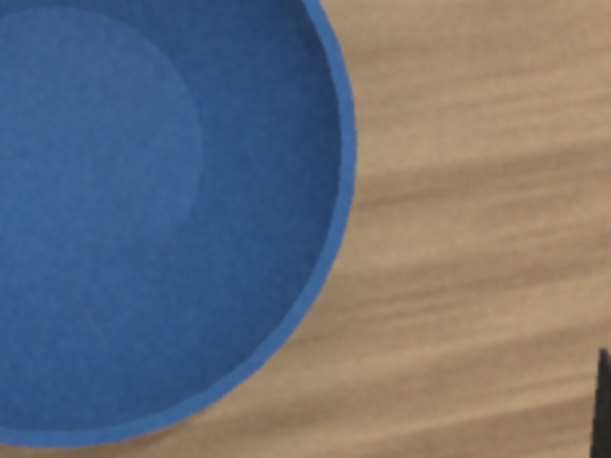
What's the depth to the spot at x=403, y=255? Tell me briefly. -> Estimated at 27 cm.
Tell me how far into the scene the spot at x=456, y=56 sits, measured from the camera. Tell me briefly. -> Looks like 27.1 cm.
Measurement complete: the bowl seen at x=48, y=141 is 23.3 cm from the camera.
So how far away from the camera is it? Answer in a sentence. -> The camera is 23.3 cm from the bowl seen at x=48, y=141.
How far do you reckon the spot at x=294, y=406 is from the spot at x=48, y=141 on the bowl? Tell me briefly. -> 7.2 cm
